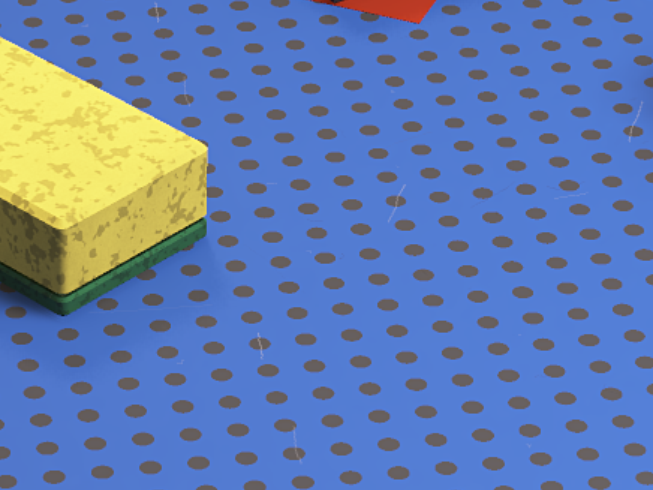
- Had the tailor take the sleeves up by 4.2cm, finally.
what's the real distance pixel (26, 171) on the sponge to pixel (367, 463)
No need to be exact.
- 13cm
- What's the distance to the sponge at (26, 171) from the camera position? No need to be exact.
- 122cm
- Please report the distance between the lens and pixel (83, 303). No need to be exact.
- 122cm
